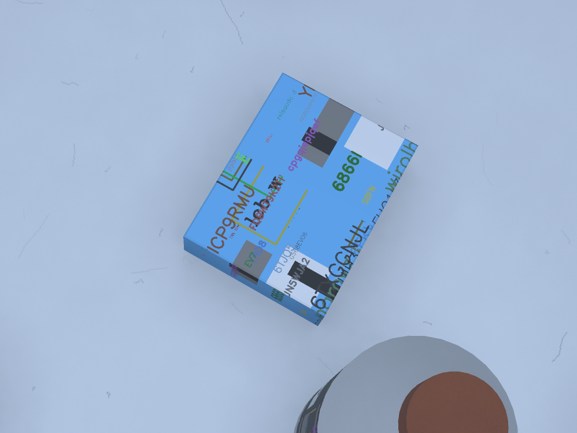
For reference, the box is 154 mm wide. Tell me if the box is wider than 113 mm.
Yes.
